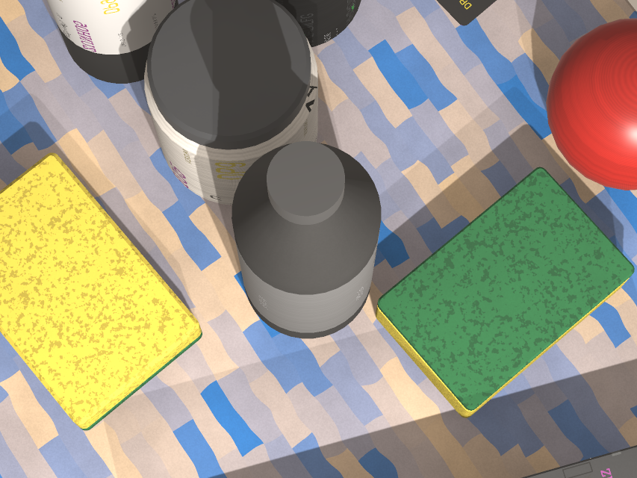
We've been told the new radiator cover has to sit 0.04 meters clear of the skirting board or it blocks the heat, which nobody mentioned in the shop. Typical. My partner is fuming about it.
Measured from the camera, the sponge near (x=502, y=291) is 0.72 meters away.
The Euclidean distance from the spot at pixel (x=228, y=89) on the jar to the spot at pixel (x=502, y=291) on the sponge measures 0.16 meters.
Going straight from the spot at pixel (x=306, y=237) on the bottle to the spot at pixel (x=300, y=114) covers 0.09 meters.
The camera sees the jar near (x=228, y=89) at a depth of 0.67 meters.
